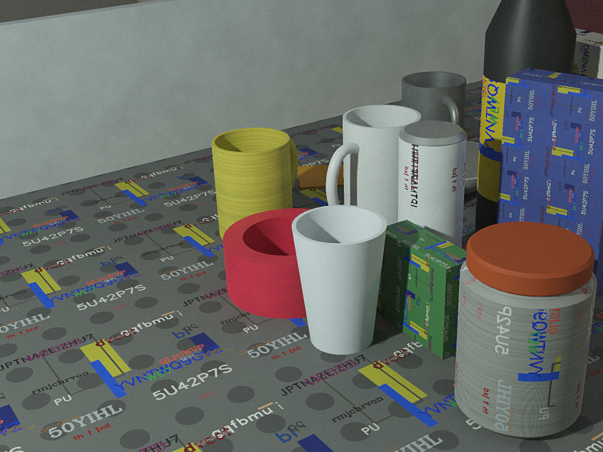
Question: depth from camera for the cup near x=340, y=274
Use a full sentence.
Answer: The camera is separated from the cup near x=340, y=274 by 571 mm.

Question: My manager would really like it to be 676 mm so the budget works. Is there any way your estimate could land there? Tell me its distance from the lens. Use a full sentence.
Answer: The camera is separated from the cup near x=340, y=274 by 571 mm.

